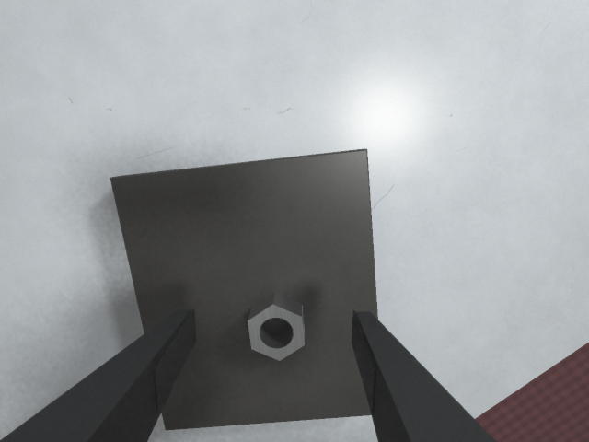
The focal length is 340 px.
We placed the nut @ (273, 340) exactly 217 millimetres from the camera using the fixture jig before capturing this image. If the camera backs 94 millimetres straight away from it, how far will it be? 311 millimetres
